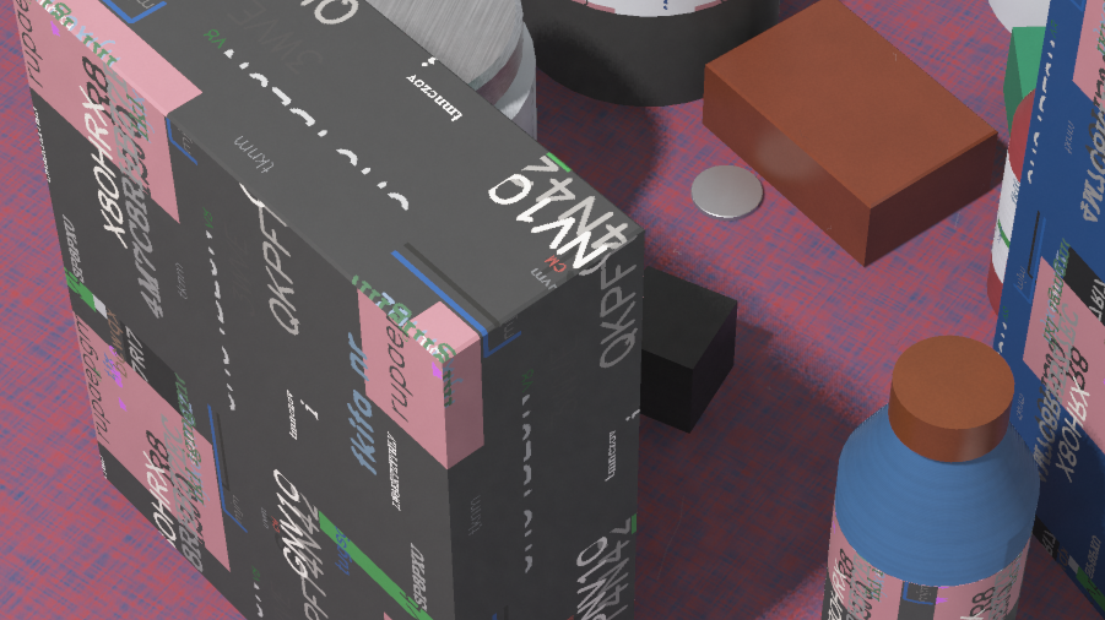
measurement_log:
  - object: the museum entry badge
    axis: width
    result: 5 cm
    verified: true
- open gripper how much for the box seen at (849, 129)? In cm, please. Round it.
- about 6 cm
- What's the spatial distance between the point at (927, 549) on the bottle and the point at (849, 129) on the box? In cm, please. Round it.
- about 21 cm
